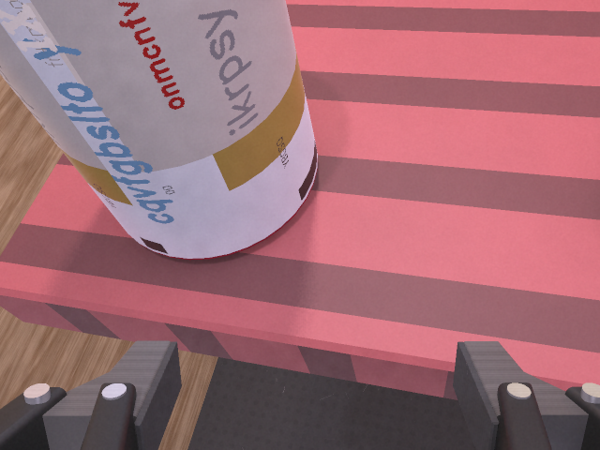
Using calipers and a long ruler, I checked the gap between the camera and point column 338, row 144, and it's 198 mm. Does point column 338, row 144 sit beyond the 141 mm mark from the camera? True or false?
True.
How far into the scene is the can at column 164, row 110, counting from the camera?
Approximately 123 mm.
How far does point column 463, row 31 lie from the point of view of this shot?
Approximately 221 mm.
